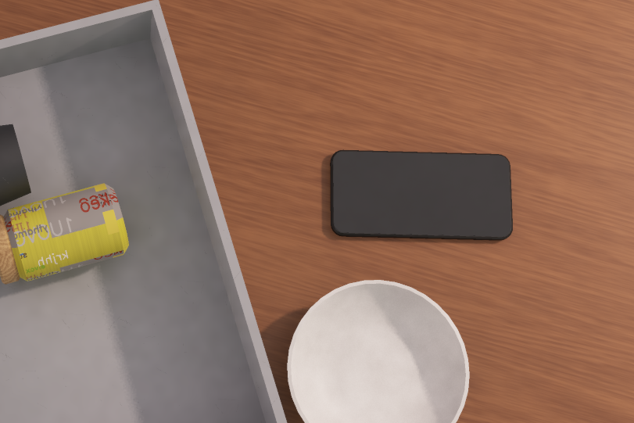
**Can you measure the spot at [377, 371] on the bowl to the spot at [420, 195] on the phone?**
~0.16 m

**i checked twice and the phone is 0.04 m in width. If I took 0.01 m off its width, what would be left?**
That comes to 0.03 m.

